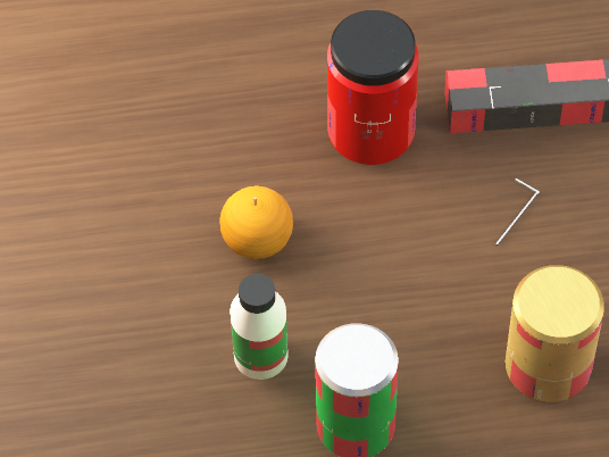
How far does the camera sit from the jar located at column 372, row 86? approx. 1.92 m
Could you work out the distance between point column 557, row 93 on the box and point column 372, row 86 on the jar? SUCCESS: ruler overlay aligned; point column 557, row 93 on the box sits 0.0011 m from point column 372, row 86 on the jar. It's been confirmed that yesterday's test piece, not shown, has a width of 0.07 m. About 0.2 m, going by the photo. Is 0.0011 m a typo?
